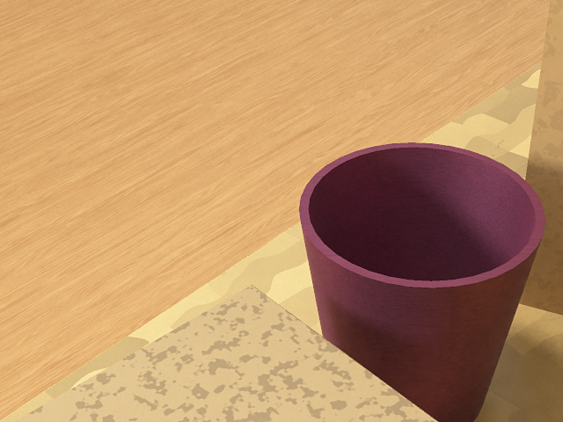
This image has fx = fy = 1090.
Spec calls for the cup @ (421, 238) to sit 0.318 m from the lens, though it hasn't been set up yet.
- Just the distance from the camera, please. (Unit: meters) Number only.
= 0.389
